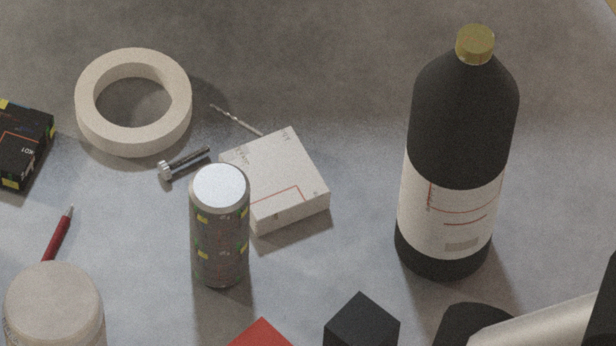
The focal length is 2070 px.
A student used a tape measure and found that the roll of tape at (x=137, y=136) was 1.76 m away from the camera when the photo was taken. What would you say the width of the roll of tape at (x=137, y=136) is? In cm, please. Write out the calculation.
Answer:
Depth ≈ 176.0 cm (as stated)
Endpoints: (75, 102), (191, 102)
Size in the image = 191 - 75 = 116 px
Real size = depth × size in the image / focal length = 176.0 × 116 / 2070 = 9.9 cm
